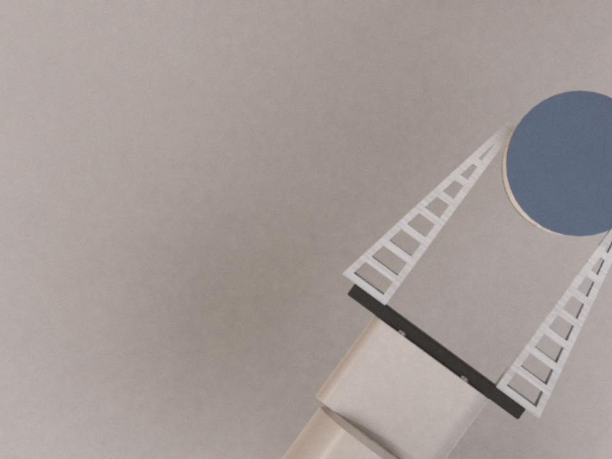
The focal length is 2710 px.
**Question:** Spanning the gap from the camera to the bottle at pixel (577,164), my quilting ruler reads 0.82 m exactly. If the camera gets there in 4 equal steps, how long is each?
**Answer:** 0.205 m

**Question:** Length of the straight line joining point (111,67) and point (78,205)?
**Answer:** 0.056 m

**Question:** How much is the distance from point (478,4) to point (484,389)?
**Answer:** 0.225 m

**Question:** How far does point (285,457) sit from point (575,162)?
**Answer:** 0.141 m

